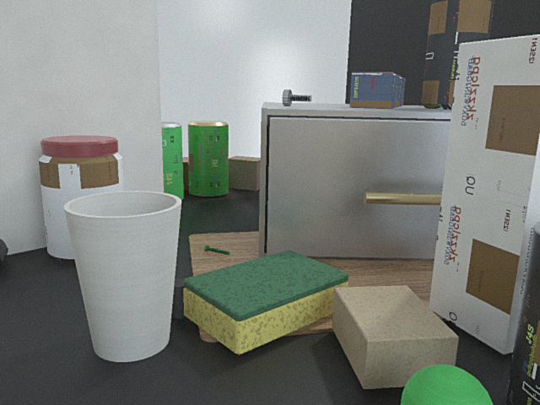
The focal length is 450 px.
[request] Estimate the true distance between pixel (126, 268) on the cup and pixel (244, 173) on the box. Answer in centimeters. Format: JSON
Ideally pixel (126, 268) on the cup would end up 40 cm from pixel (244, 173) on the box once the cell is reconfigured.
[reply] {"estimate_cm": 54.1}
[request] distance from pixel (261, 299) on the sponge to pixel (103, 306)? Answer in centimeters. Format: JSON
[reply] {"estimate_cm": 10.2}
